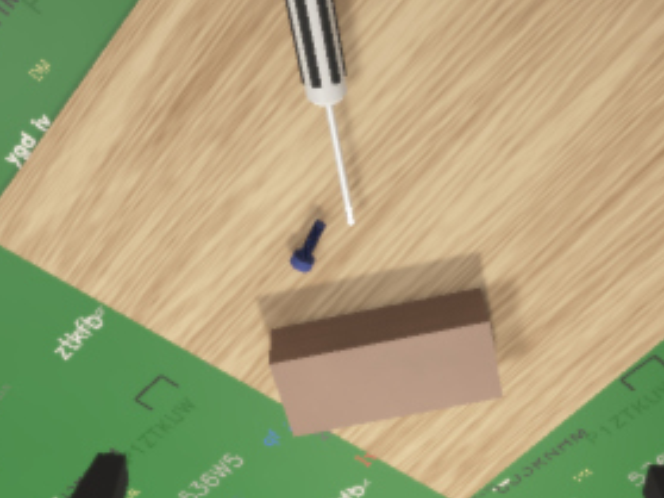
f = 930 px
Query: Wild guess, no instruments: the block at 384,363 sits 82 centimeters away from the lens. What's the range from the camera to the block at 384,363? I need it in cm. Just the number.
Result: 45.3
